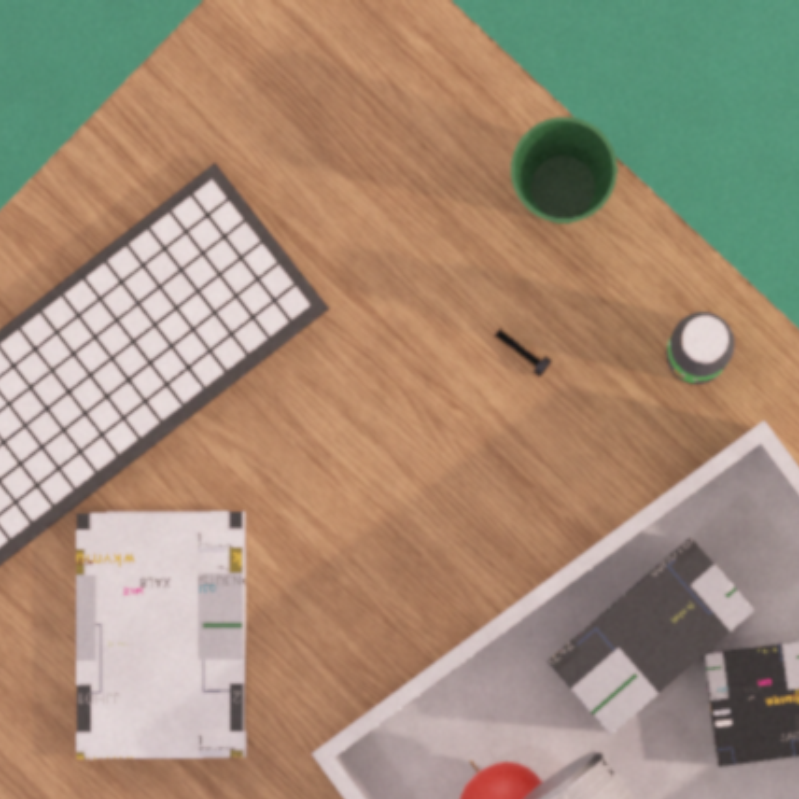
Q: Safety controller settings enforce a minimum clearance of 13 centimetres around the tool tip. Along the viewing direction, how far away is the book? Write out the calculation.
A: Physical size ~ 16.9 cm
Opposite edges: (161, 512), (161, 756)
Size in the image = 756 - 512 = 244 px
Focal length ~ 3390 px
Depth = focal length * physical size / size in the image = 3390 * 16.9 / 244 = 234.8 cm
